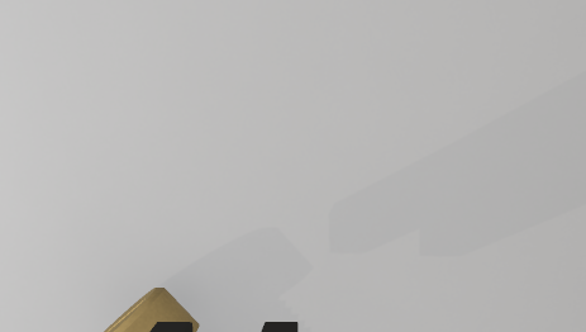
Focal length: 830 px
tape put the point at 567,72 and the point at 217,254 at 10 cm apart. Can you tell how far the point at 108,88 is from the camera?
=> Approx. 21.3 cm.
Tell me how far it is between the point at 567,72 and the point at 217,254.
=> 10 cm.
